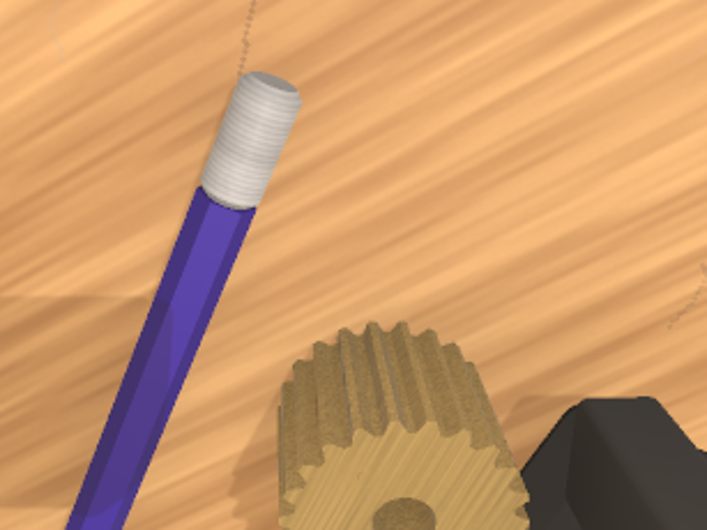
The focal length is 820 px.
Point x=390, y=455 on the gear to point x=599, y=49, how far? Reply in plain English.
The straight-line distance between point x=390, y=455 on the gear and point x=599, y=49 is 0.051 m.

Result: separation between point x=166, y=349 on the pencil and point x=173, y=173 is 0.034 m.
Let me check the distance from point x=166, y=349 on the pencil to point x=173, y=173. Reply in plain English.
Straight-line distance, point x=166, y=349 on the pencil to point x=173, y=173: 0.034 m.

